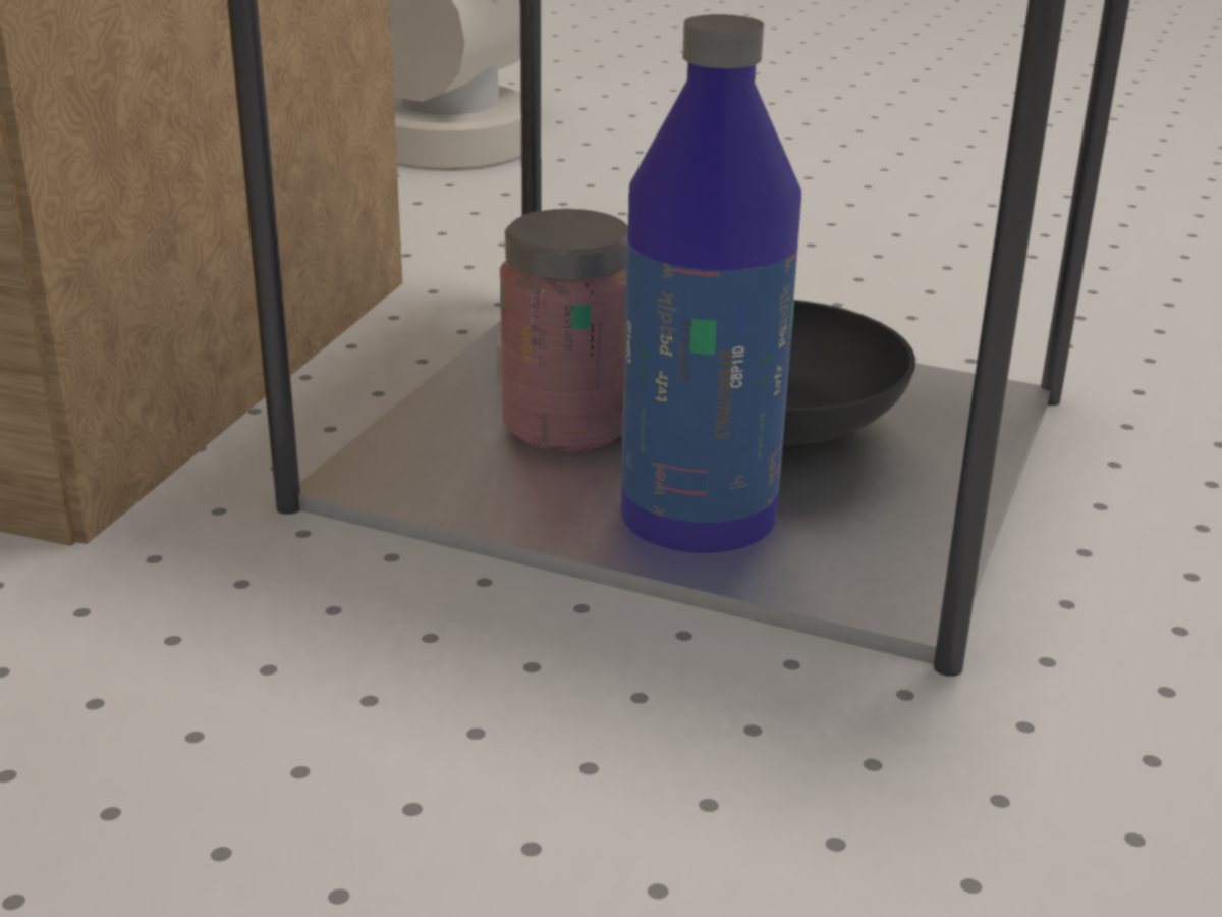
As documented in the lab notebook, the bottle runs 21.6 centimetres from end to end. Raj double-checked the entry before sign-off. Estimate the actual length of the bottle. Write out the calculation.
Actual span = 21.6 cm (your figure)
There's nothing to calculate: the length is 21.6 cm.
